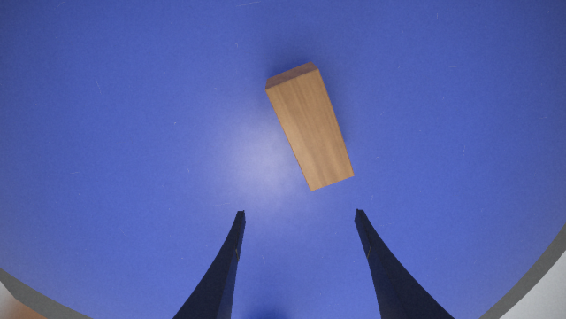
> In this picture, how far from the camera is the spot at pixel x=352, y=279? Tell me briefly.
Estimated at 303 millimetres.
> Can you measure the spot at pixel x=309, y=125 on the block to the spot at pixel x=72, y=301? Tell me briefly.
Straight line: 656 millimetres.
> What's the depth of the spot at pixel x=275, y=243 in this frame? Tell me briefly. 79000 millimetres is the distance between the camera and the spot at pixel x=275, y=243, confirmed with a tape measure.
79000 millimetres can't be right. It looks like about 261 millimetres.
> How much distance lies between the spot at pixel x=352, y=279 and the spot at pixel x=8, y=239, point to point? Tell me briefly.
Around 669 millimetres, point to point.
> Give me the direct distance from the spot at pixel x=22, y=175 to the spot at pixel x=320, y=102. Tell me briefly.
About 382 millimetres.
